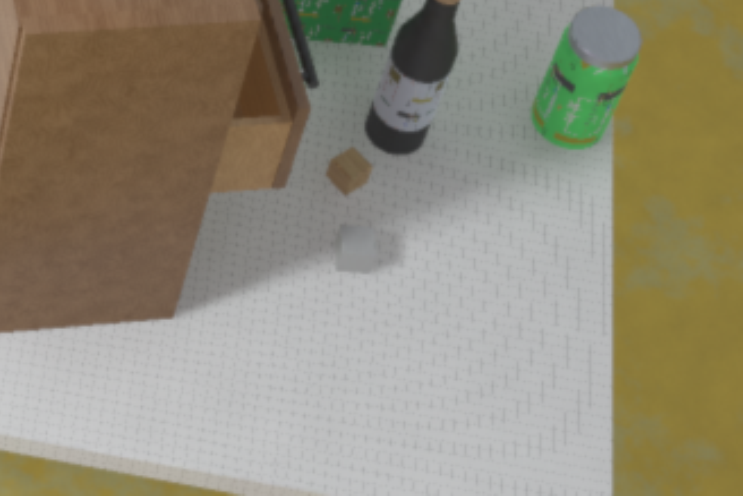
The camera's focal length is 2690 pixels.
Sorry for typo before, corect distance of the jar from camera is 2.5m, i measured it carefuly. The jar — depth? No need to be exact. 2.5m
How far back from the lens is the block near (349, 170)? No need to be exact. 2.5m
